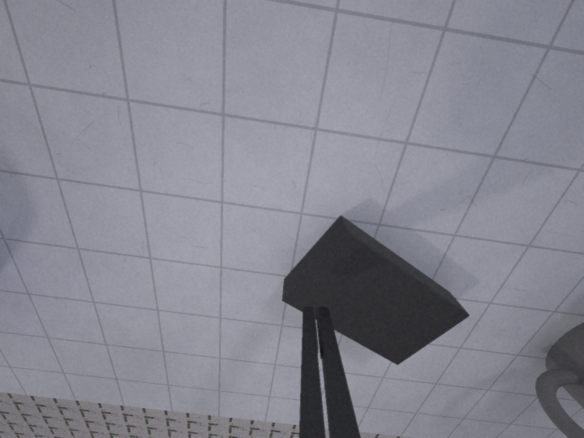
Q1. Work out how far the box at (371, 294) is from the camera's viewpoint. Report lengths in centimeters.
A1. Depth: 13.2 cm.

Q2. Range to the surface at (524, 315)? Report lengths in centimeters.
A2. Looks like 16.4 cm.

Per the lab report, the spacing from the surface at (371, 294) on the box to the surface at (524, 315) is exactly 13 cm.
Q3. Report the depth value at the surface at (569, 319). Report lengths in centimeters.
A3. The camera is 16.7 cm from the surface at (569, 319).

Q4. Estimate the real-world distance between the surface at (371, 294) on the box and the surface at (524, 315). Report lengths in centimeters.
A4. The stated value is 13 cm.

